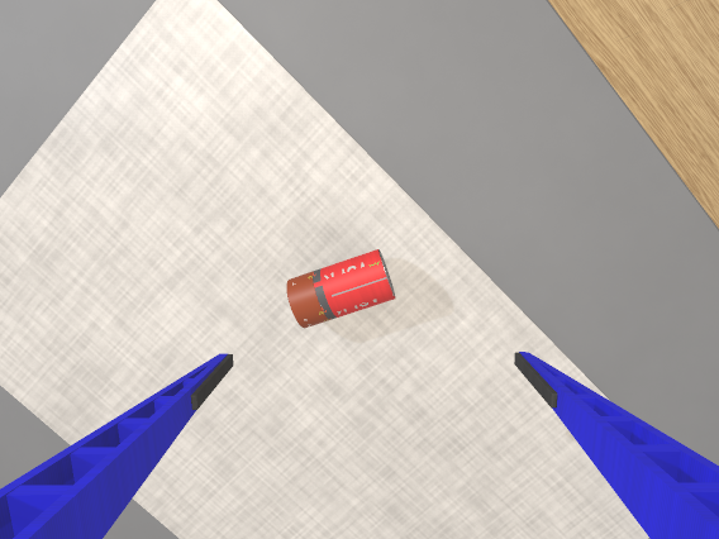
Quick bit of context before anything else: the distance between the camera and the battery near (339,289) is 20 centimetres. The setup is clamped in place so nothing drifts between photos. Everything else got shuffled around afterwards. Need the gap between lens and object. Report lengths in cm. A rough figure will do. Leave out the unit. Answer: 20
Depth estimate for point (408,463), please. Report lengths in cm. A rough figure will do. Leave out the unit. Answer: 24
